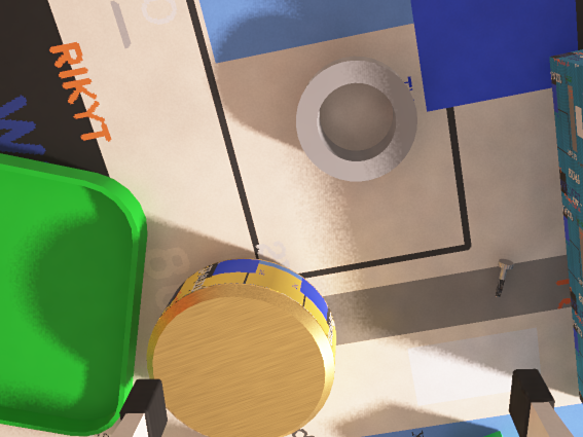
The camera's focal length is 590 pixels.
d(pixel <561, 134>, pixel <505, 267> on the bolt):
6.6 centimetres
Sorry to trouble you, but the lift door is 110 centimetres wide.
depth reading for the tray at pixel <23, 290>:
29.7 centimetres
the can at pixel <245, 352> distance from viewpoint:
26.1 centimetres
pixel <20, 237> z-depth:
28.7 centimetres
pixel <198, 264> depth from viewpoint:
28.7 centimetres
